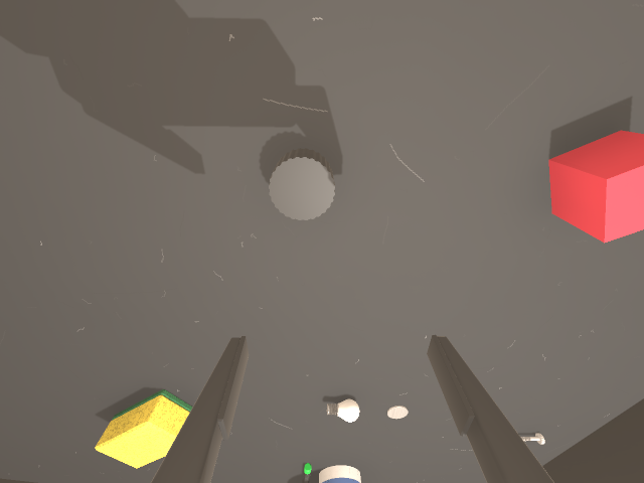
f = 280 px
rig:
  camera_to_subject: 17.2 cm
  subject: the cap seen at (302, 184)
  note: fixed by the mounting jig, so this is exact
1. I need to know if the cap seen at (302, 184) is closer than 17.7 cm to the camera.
yep
